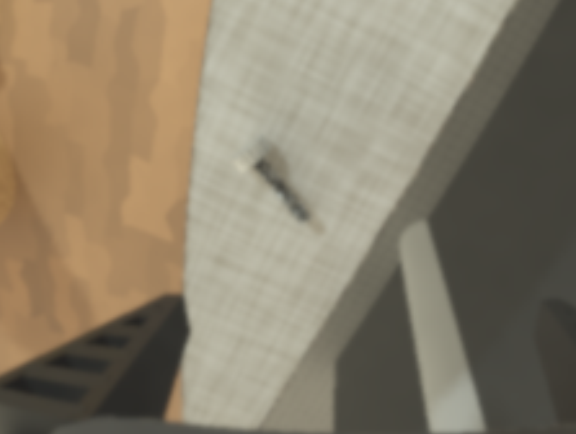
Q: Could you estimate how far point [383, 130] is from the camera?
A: Its depth is about 0.184 meters.
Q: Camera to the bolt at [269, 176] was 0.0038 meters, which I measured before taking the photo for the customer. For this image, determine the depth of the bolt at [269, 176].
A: About 0.187 meters, going by the photo. Is 0.0038 meters a typo?
